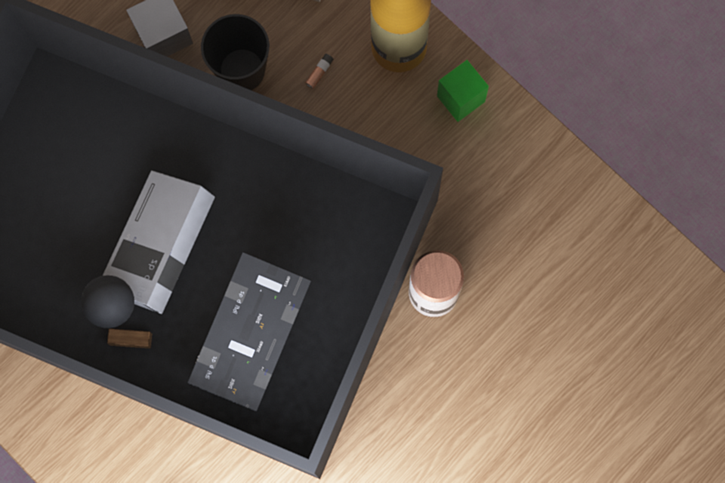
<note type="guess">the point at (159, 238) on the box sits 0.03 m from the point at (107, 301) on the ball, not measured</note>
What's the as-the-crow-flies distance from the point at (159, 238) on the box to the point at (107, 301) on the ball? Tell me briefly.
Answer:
Just about 0.12 m.
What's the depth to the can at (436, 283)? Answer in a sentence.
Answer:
That's 1.77 m.
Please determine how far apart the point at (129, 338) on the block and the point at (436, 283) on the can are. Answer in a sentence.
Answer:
The distance is about 0.41 m.
